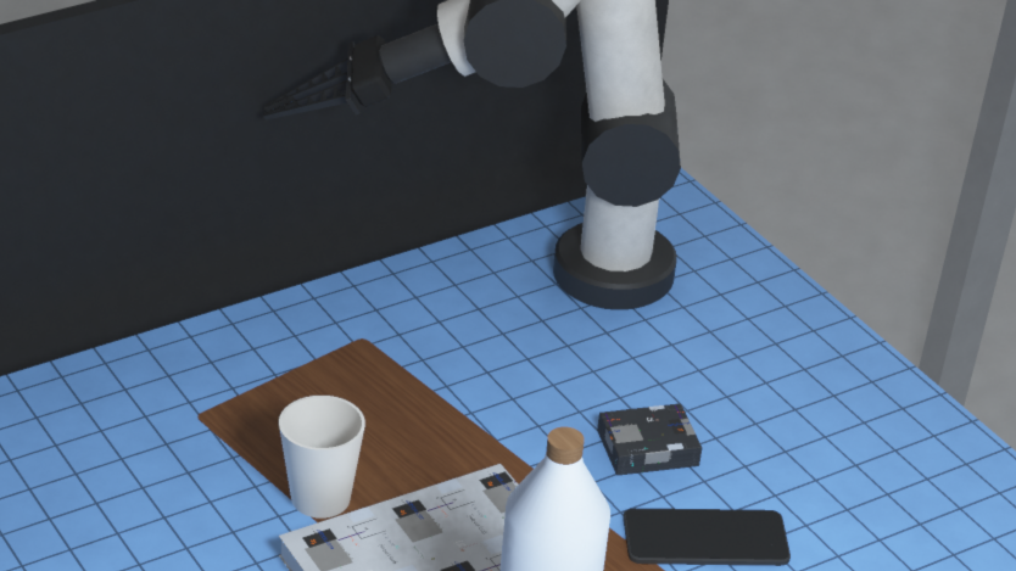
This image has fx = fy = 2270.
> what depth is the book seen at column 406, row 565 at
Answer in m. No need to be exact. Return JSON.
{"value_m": 2.2}
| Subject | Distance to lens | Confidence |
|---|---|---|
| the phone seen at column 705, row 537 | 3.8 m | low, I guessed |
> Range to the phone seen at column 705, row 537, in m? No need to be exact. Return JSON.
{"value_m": 2.2}
